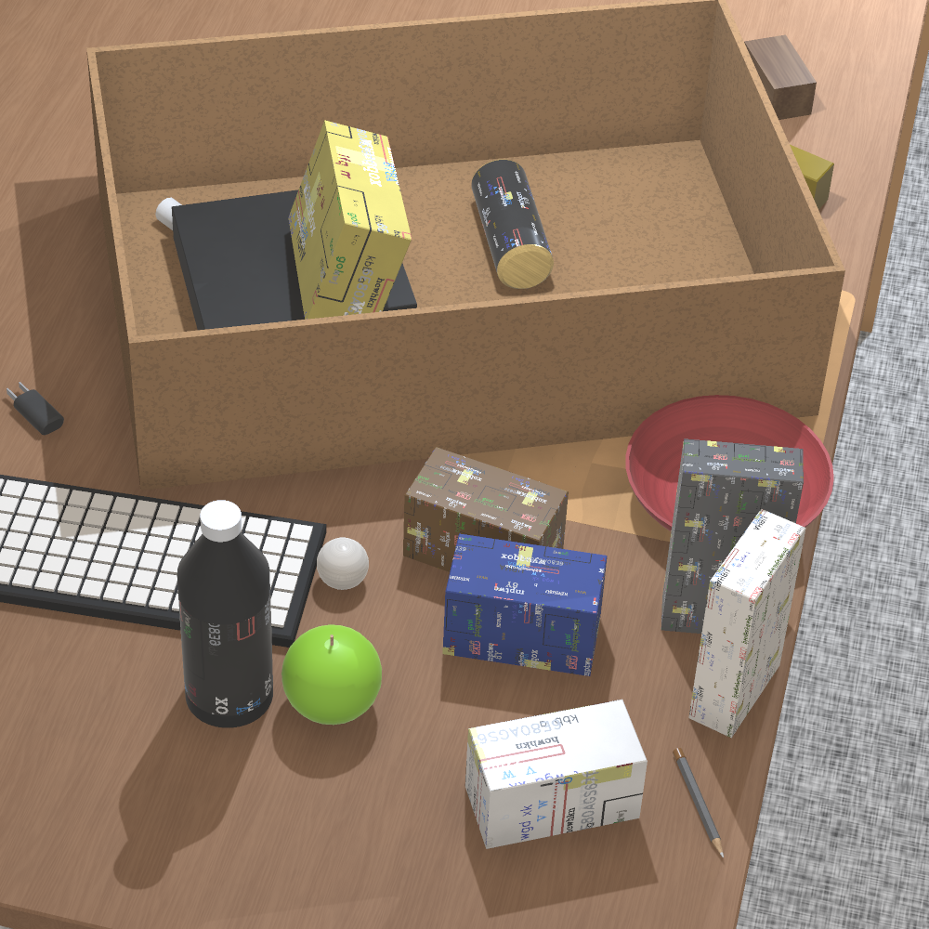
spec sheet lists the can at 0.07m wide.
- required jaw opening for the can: 0.07m
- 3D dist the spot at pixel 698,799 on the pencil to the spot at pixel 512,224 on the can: 0.86m
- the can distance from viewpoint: 3.18m
